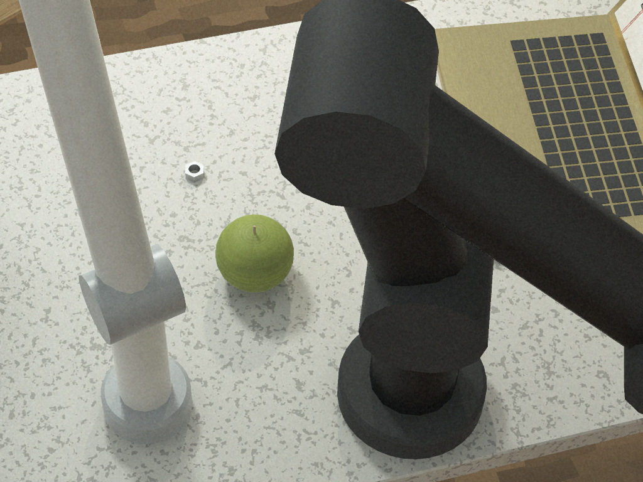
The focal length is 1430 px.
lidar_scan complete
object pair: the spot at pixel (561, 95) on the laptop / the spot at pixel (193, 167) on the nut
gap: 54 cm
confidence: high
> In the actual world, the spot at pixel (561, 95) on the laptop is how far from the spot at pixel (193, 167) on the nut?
54 cm.
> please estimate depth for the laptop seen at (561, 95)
206.1 cm.
